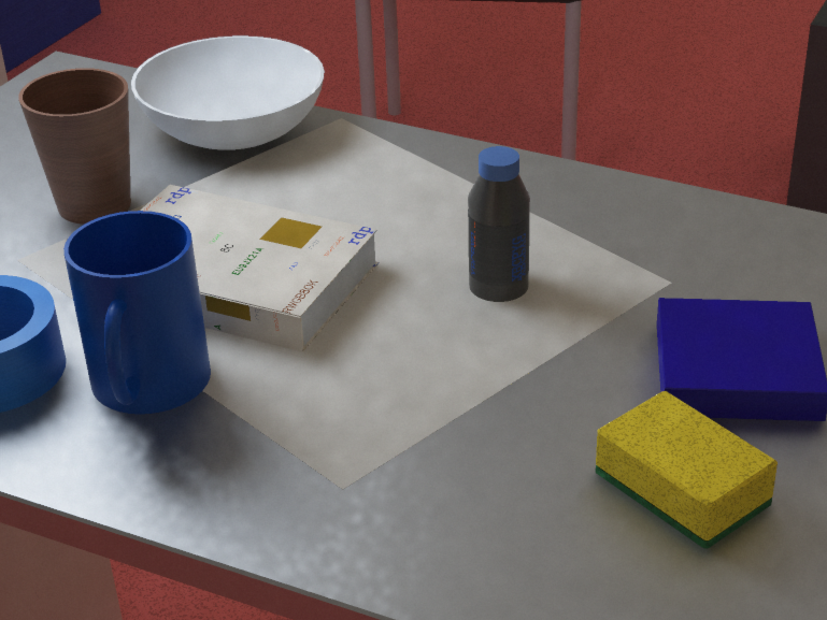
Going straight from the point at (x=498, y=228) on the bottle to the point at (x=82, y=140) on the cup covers 34 centimetres.
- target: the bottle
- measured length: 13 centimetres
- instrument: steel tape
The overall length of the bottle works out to 13 centimetres.
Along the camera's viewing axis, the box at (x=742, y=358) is 114 centimetres out.
